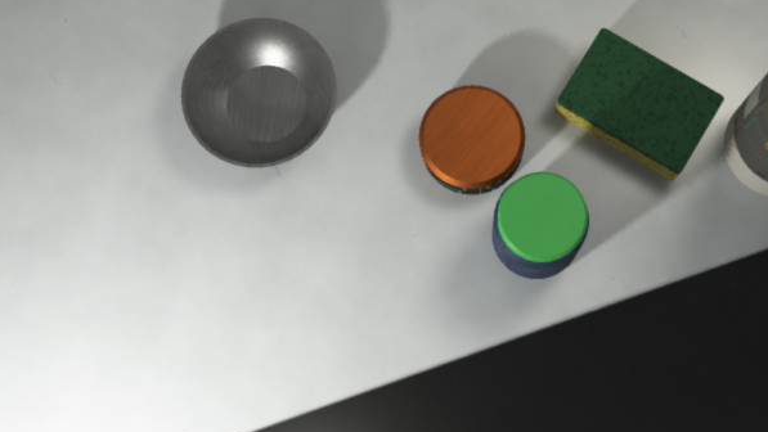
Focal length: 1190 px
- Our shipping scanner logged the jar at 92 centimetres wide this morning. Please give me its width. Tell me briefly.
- About 6.9 centimetres, going by the photo. Is 92 centimetres a typo?
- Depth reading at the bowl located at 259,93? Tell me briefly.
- 98.4 centimetres, roughly.
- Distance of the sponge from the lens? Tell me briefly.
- Approximately 95 centimetres.
